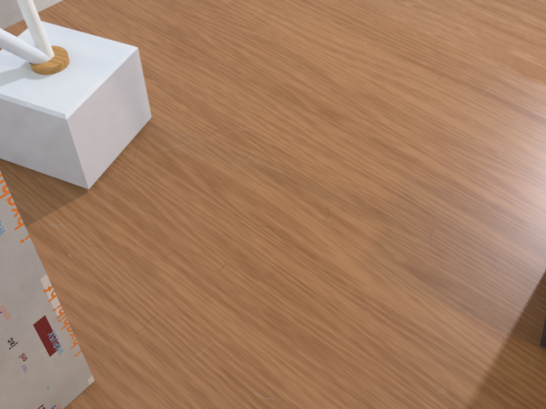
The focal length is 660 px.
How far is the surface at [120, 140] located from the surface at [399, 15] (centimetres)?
Close to 158cm.
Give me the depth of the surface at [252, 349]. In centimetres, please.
36cm, roughly.
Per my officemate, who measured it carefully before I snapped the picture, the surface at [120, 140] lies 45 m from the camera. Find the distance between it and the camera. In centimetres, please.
About 45cm, going by the photo. Is 45 m a typo?
